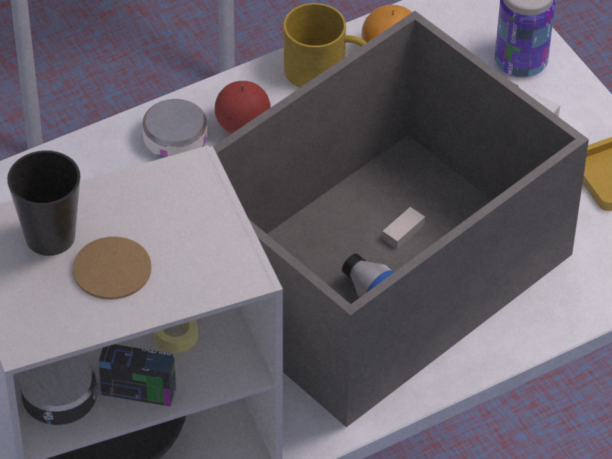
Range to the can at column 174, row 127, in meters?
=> about 3.23 meters
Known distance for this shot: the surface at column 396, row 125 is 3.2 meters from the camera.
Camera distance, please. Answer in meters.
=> 3.2 meters
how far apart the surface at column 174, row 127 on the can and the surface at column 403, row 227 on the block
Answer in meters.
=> about 0.33 meters
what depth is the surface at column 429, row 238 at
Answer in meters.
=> about 3.12 meters
